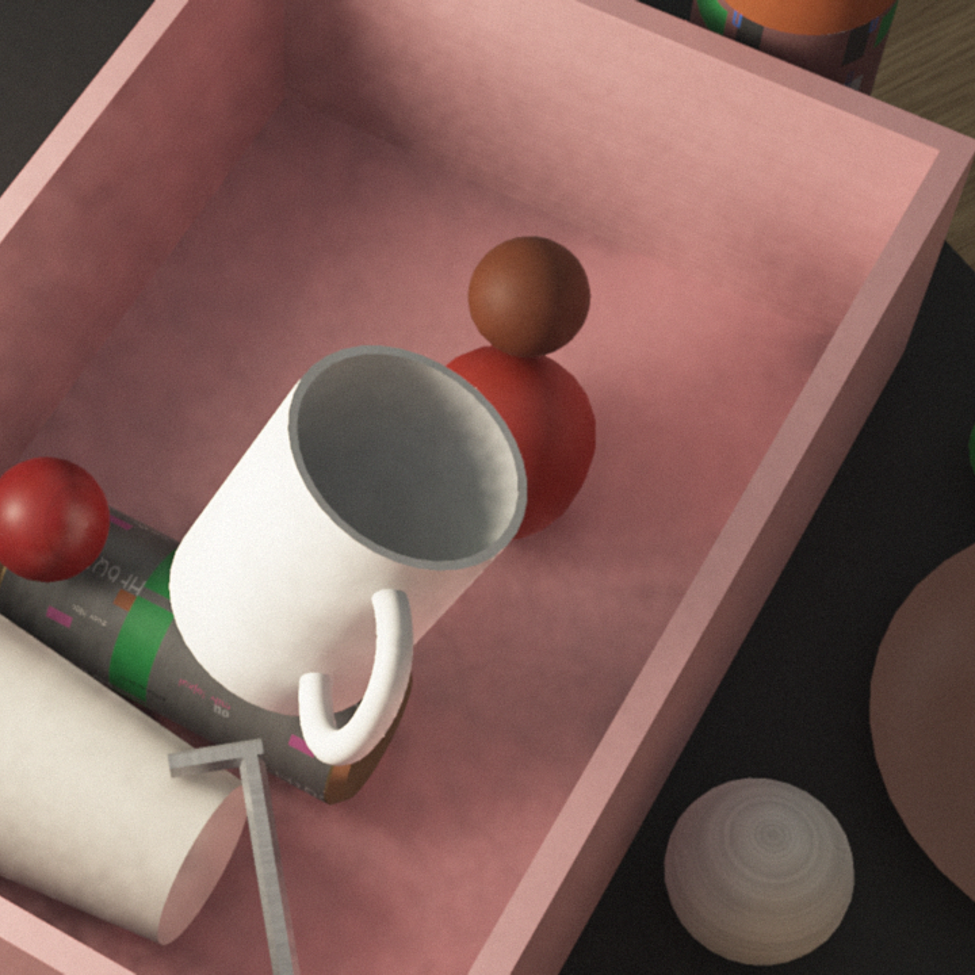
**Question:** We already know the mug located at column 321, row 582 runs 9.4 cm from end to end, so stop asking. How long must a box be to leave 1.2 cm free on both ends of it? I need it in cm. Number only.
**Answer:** 11.8

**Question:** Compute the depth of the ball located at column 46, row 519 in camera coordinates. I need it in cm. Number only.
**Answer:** 63.1

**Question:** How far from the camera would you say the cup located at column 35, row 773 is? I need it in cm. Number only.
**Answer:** 61.2

